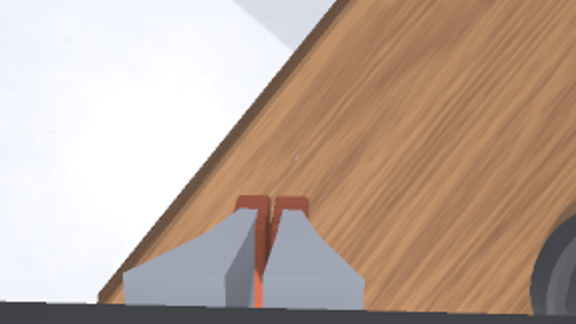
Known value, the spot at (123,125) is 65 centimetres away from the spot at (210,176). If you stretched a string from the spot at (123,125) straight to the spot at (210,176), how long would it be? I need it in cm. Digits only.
65
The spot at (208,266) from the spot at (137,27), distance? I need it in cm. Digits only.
88.6
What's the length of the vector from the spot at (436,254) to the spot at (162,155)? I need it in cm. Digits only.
66
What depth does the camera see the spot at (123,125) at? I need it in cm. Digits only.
97.4
